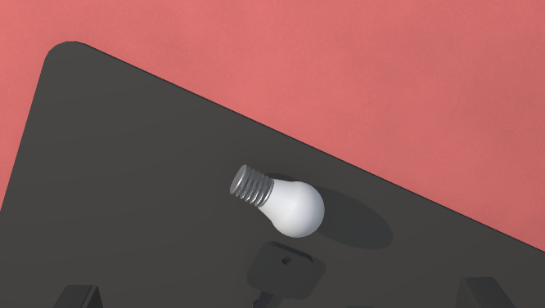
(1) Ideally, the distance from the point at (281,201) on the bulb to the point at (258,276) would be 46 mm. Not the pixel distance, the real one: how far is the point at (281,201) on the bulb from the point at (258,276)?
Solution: 47 mm
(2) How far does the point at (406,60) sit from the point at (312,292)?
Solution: 105 mm
